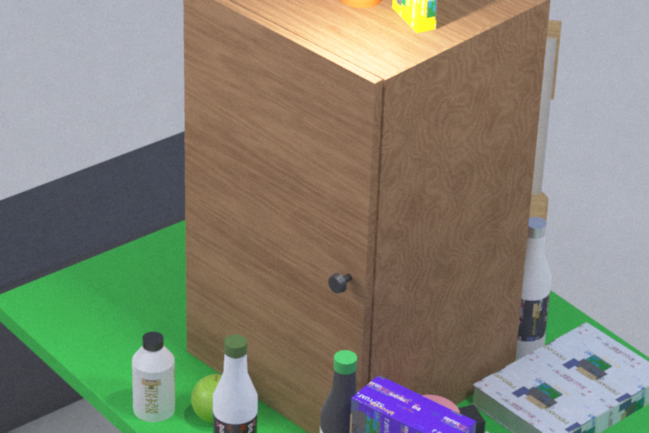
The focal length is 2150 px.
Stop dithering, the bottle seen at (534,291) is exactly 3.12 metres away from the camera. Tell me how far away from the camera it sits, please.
3.12 metres
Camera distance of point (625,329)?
Approx. 4.8 metres
